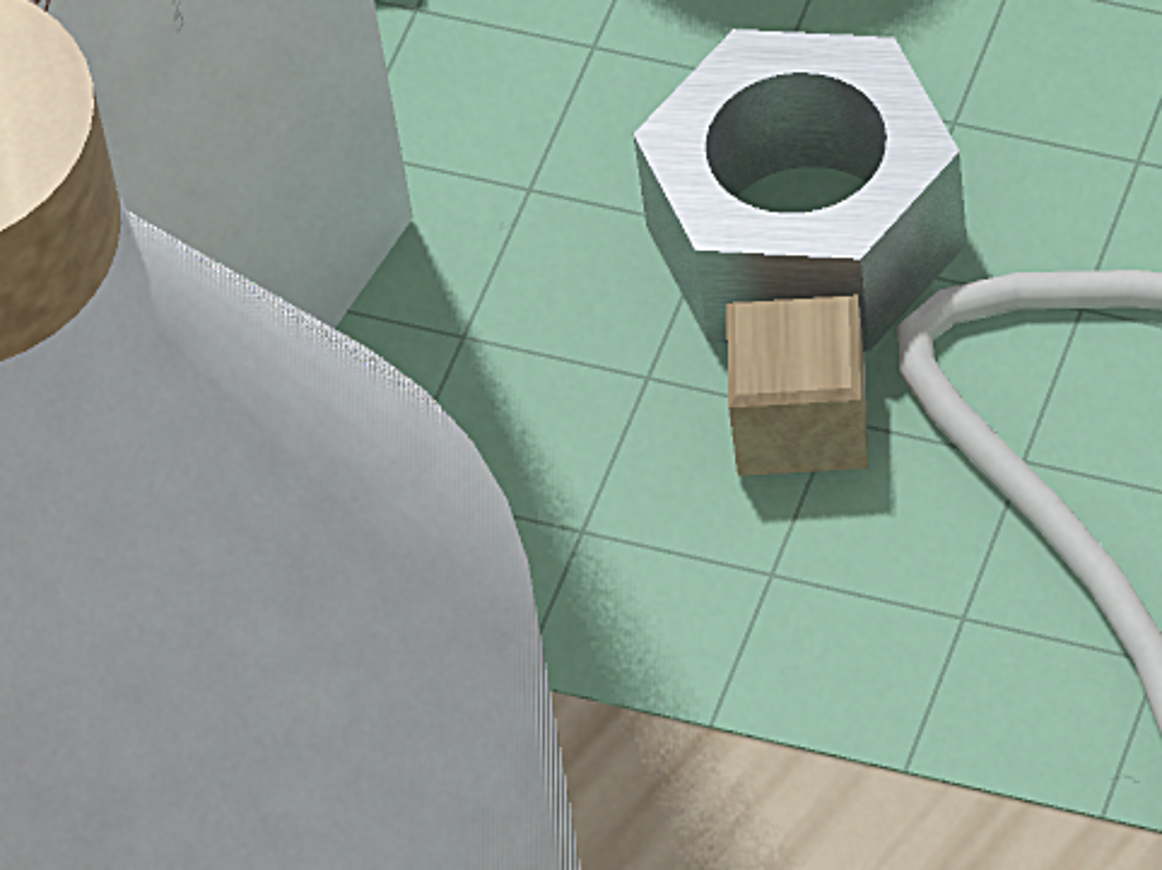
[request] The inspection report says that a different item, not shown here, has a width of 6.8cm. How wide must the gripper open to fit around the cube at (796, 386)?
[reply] 1.8cm.
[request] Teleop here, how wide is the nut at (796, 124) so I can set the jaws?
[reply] 4.3cm.
